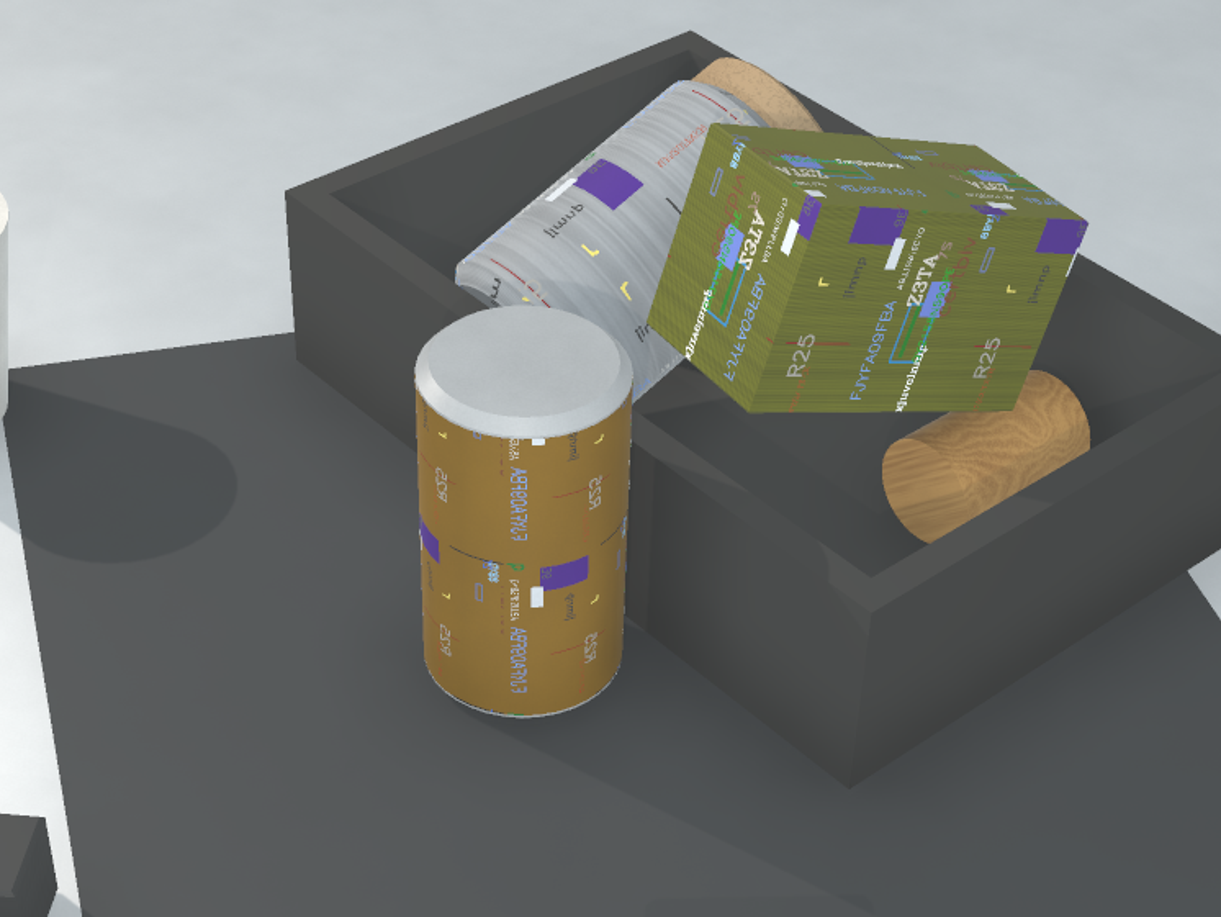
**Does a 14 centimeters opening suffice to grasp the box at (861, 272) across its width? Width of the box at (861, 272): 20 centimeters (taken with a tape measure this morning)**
No

